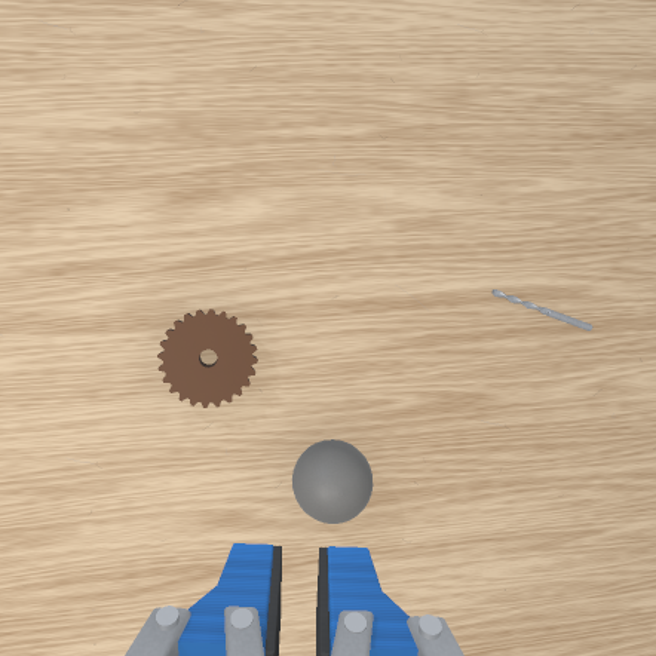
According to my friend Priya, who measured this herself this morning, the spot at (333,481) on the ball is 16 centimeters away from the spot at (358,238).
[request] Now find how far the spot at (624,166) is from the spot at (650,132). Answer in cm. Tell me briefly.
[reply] It comes to 3.4 centimeters.
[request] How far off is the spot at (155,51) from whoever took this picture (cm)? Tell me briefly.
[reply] Depth: 36 centimeters.
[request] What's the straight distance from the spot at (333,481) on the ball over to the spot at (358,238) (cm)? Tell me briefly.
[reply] I'll go with the given 16 centimeters.
